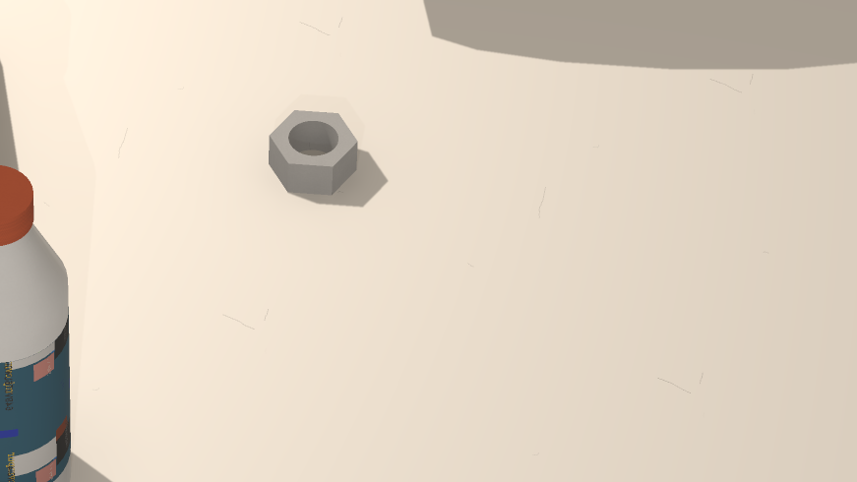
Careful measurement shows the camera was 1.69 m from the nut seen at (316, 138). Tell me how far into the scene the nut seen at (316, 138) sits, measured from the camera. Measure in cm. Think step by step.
Distance from the camera = 169.0 cm, as given
No estimate is needed, so the answer is 169.0 cm.
